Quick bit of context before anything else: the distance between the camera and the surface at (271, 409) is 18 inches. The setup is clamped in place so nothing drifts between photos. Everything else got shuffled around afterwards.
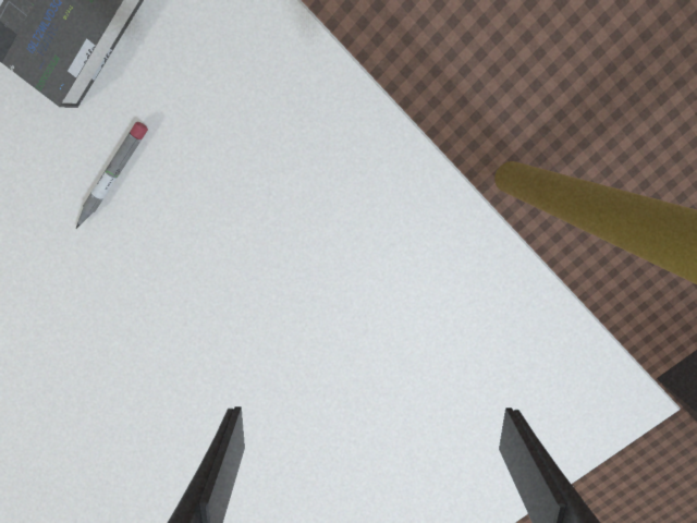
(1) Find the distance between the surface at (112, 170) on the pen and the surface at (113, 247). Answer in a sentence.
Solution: The 3D distance between the surface at (112, 170) on the pen and the surface at (113, 247) comes to 3 inches.
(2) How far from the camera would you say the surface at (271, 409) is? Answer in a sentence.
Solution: Relative to the camera, the surface at (271, 409) sits at a depth of 18 inches.
